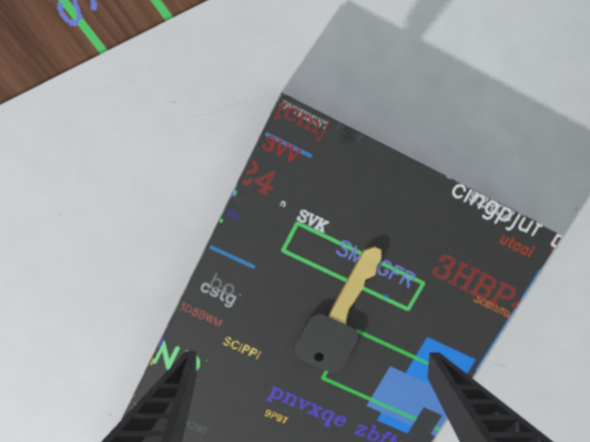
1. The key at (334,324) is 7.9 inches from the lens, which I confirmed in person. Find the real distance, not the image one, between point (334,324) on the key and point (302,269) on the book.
Around 0.9 inches.
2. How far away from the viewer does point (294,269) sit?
Around 7.8 inches.
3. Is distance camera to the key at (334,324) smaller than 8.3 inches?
Yes.
